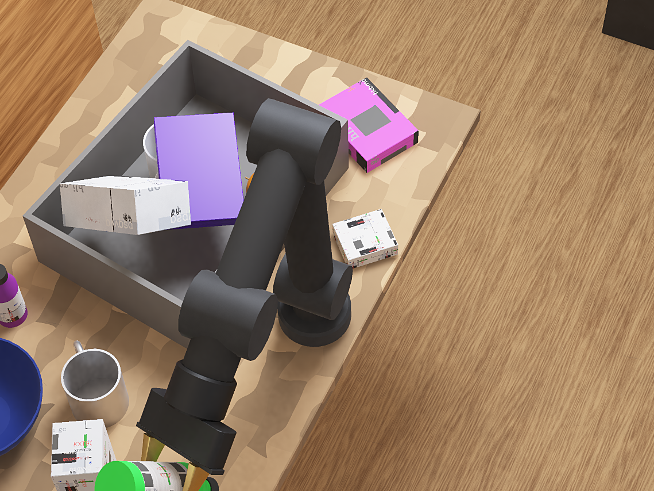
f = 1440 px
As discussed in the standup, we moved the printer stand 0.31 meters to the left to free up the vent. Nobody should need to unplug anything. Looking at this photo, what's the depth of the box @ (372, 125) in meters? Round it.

2.3

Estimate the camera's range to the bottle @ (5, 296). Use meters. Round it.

2

